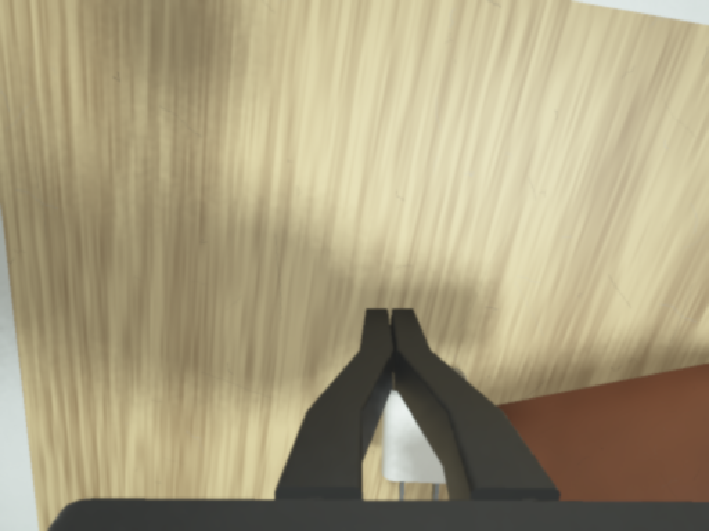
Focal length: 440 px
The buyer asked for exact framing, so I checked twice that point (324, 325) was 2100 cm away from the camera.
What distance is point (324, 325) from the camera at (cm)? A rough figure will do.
2100 cm can't be right. It looks like about 15 cm.

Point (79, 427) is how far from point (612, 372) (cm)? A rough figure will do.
roughly 21 cm

